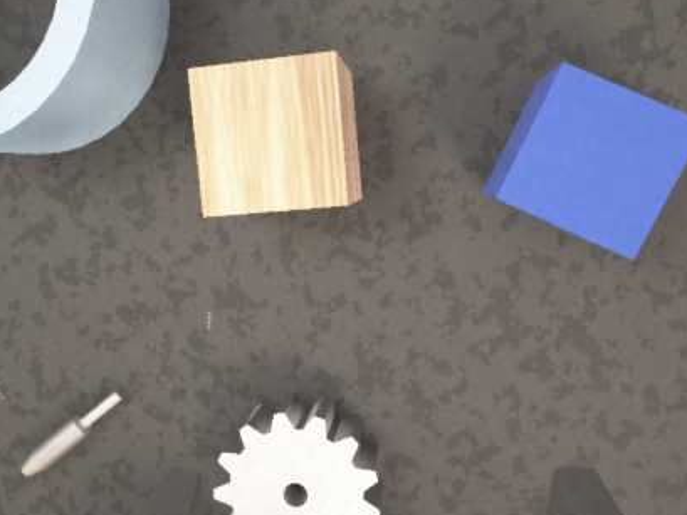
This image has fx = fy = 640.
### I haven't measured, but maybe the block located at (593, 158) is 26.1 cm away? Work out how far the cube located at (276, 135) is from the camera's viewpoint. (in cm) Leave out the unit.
16.5

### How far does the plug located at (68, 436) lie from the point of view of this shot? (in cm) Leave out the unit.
21.9

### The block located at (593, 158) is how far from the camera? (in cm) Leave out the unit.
15.9

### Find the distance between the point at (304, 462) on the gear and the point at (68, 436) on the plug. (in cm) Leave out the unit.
8.5

